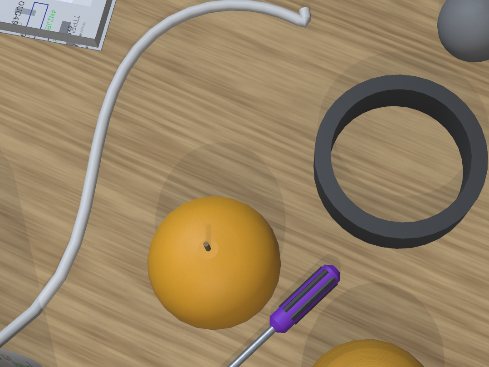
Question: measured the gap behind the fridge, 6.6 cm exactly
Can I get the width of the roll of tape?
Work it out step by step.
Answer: Depth ≈ 43.6 cm
Edge pixels: (314, 152), (487, 171)
Span in the image = sqrt((487 - 314)^2 + (171 - 152)^2) = 174 px
Focal length ≈ 810 px
Actual span = depth * span in the image / focal length = 43.6 * 174 / 810 = 9.4 cm
